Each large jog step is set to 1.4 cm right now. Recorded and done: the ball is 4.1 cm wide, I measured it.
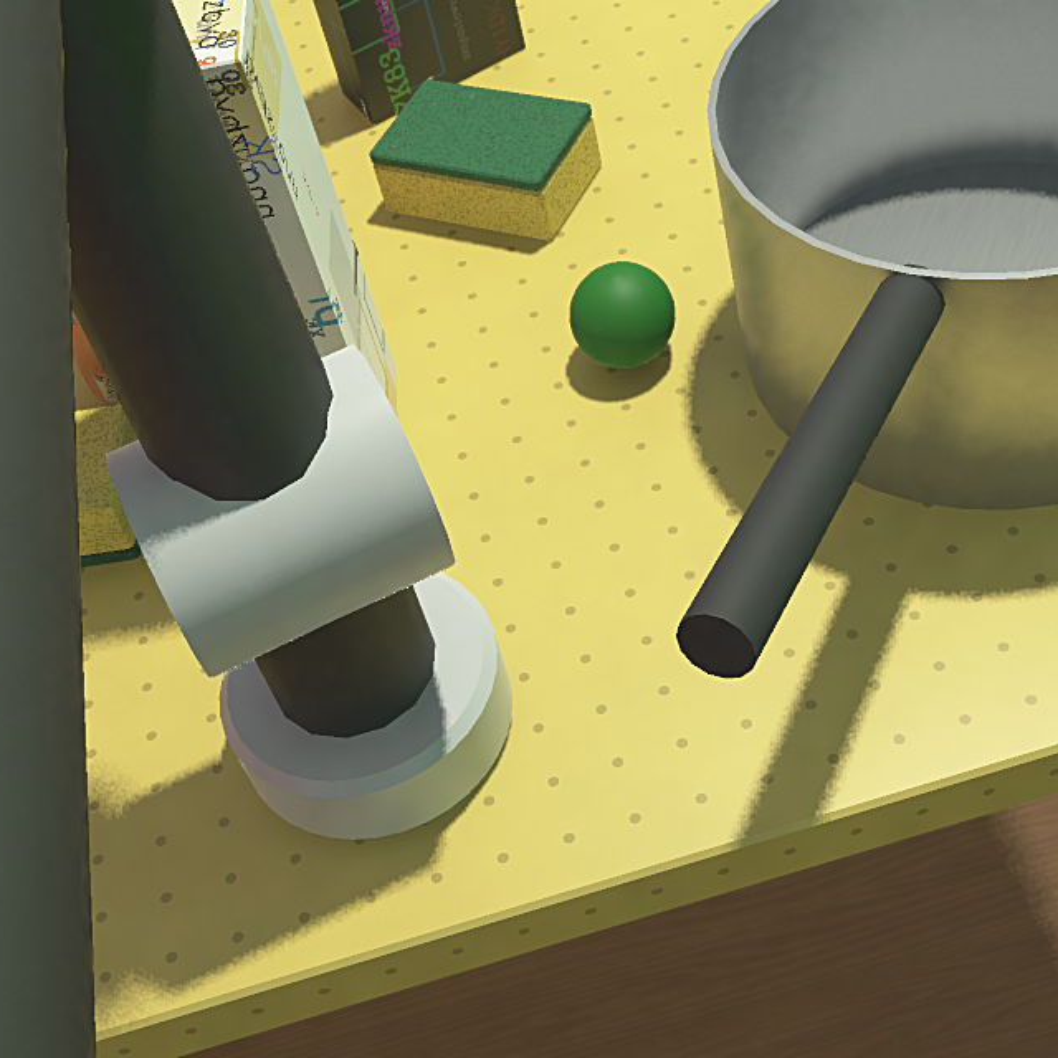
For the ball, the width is 4.1 cm.
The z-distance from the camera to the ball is 66.8 cm.
